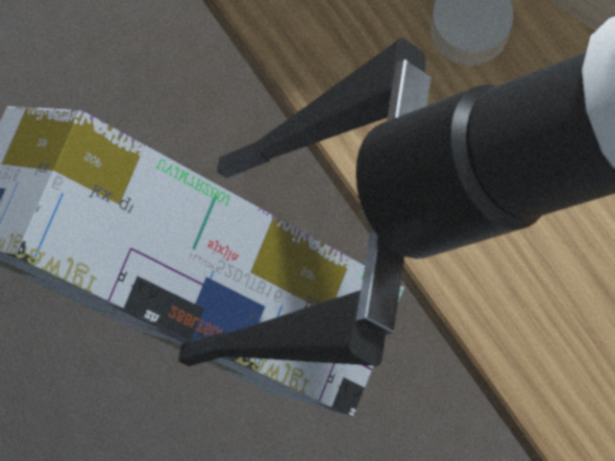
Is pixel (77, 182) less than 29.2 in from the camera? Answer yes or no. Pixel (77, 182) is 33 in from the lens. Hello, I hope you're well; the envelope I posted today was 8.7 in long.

no

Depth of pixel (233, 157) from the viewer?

36.5 in

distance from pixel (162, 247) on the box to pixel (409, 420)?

43.4 in

